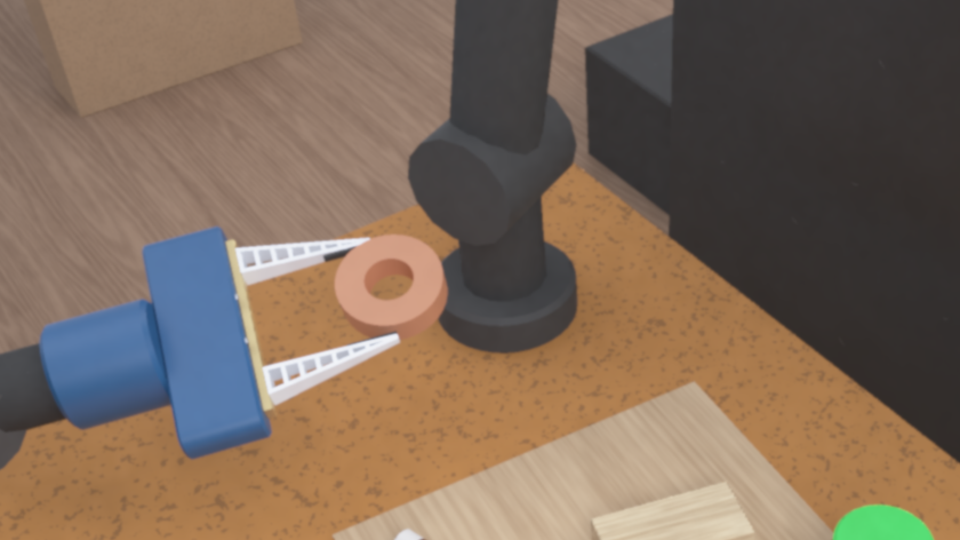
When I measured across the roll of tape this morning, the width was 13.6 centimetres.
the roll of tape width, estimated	13.6 centimetres
